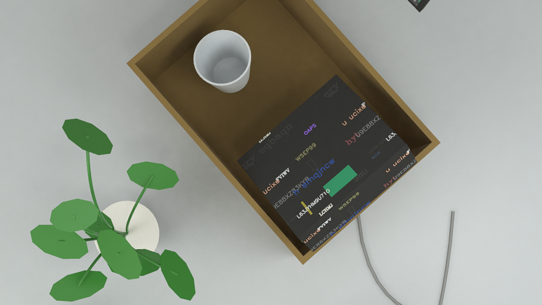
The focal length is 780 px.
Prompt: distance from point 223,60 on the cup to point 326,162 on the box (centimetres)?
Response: 27.2 cm.

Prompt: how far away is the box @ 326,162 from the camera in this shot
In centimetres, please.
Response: 108.7 cm.

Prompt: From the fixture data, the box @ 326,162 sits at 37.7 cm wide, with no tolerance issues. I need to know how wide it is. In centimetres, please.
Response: 37.7 cm.

